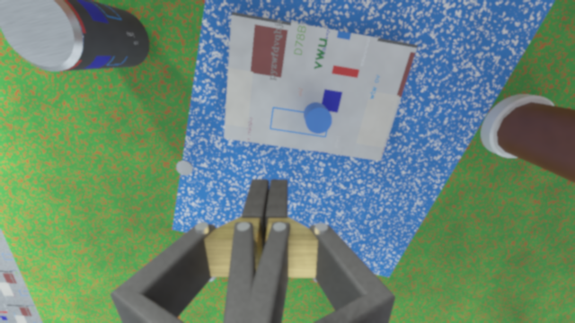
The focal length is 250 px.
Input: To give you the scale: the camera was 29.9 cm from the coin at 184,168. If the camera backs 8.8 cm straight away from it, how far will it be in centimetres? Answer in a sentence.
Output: Going by the figure you gave, it's 38.7 cm.
